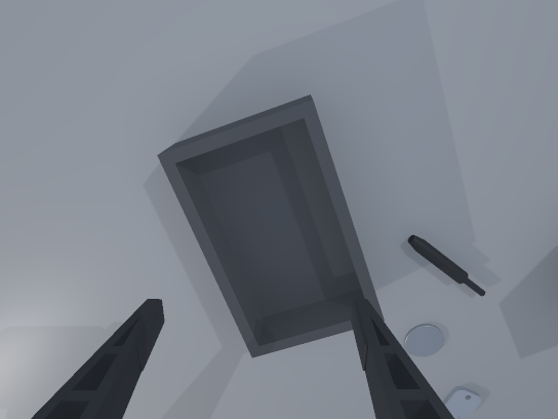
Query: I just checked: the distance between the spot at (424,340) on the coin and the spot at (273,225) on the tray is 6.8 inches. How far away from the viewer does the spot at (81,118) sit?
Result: 11.5 inches.
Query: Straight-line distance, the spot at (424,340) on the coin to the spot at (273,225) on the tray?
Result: 6.8 inches.
